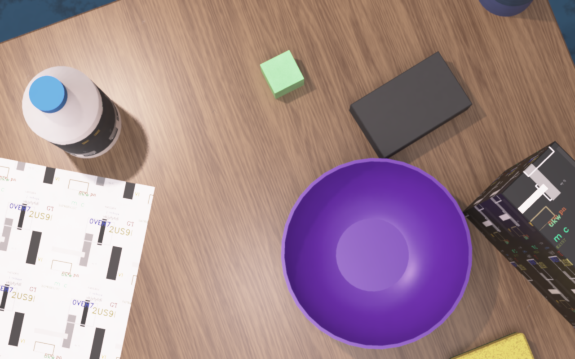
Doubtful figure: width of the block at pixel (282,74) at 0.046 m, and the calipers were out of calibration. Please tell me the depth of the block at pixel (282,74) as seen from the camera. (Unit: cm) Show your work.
True span ~ 3.3 cm
Edges: (267, 82), (297, 67)
Span in the image = sqrt((297 - 267)**2 + (82 - 67)**2) = 34 px
Focal length ~ 1080 px
Depth = focal length * true span / span in the image = 1080 * 3.3 / 34 = 104.8 cm
